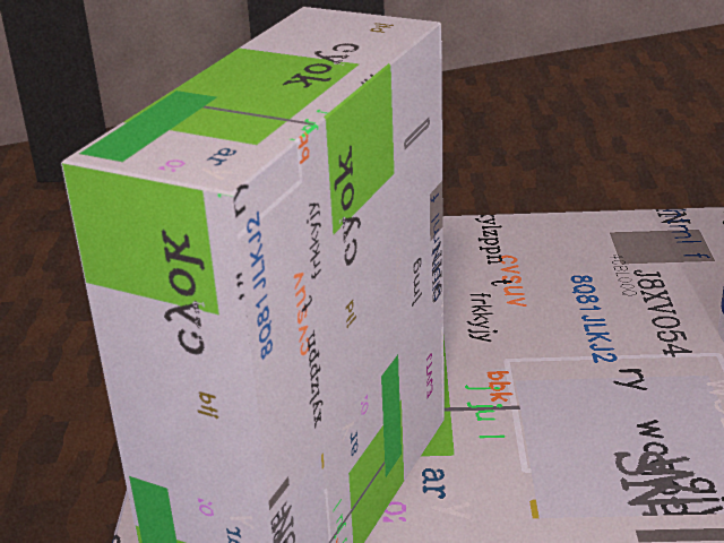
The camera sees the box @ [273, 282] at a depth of 36.6 cm.
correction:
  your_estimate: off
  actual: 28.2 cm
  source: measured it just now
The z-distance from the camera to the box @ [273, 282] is 28.2 cm.
